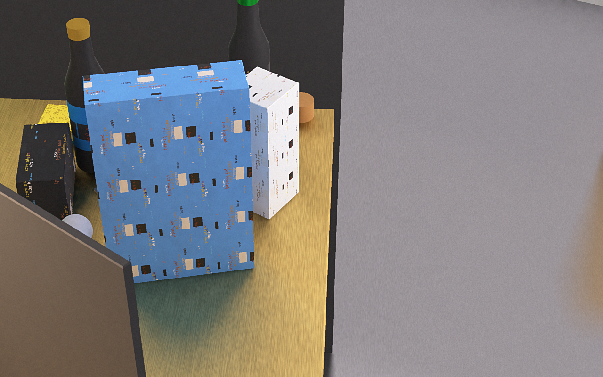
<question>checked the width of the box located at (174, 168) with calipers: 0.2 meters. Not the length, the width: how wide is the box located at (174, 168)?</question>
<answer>0.2 meters.</answer>
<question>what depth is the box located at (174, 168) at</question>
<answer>1.4 meters.</answer>
